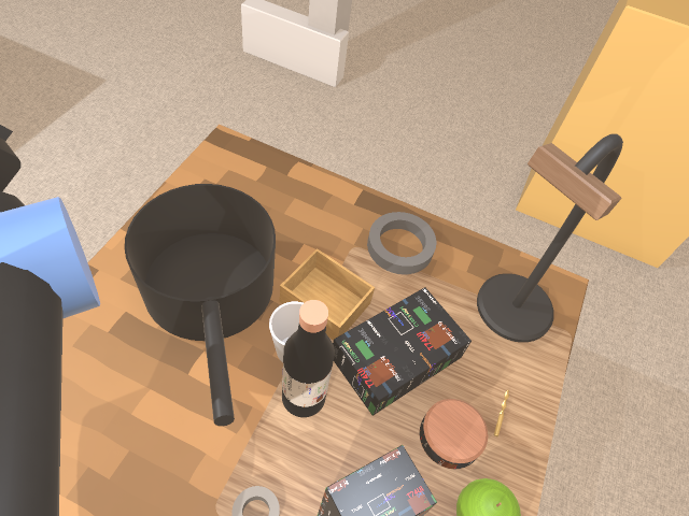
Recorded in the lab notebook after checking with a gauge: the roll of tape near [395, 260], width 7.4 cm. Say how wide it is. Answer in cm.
7.4 cm

